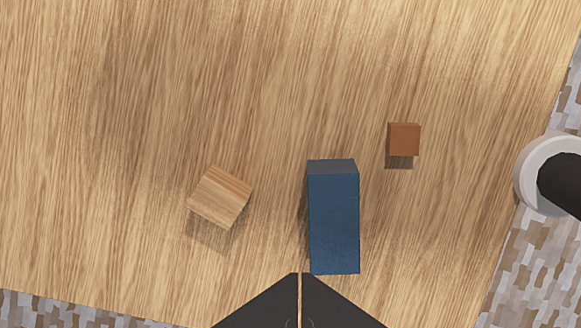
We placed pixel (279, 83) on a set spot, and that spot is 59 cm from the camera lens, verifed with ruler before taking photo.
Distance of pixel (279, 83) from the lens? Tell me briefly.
The z-distance from the camera to pixel (279, 83) is 59 cm.
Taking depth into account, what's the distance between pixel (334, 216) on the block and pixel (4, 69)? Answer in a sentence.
A straight line from pixel (334, 216) on the block to pixel (4, 69) would be 45.9 cm long.
